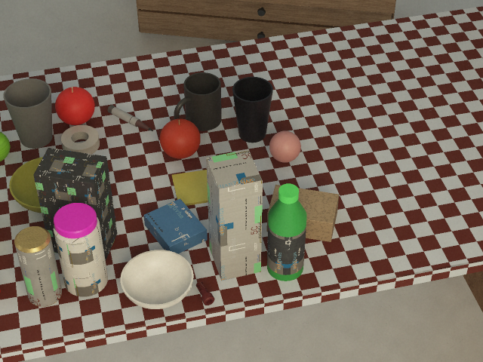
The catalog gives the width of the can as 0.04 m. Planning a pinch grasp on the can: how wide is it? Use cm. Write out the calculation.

True size = 4.0 cm (given)
Answer: 4.0 cm
